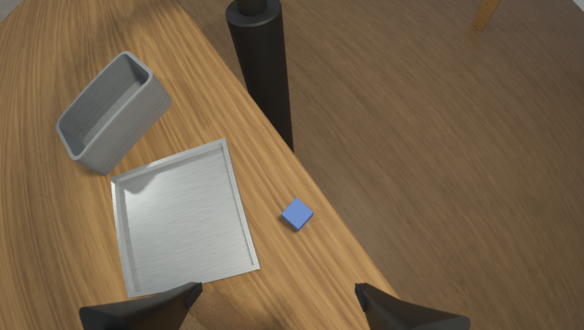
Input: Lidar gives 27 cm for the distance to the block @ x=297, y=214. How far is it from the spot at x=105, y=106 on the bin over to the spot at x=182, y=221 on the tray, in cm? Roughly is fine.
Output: 22 cm
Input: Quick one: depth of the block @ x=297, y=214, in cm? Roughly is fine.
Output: 27 cm
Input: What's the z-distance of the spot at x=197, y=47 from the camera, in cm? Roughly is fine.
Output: 38 cm
